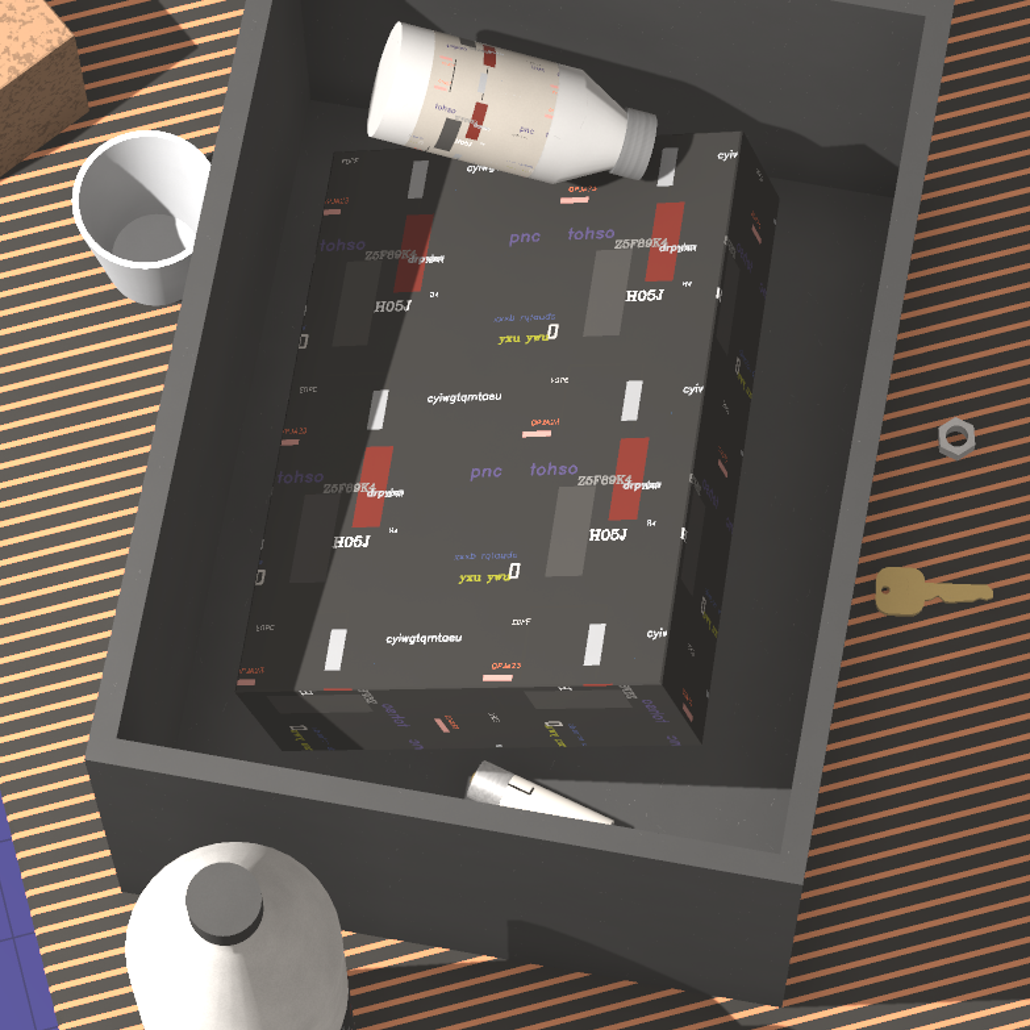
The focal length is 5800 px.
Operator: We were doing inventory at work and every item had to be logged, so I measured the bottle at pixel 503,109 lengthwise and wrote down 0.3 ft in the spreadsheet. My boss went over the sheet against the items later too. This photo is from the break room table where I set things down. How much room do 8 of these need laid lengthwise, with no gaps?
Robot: 2.4 ft
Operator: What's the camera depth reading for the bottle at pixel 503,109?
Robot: 6 ft
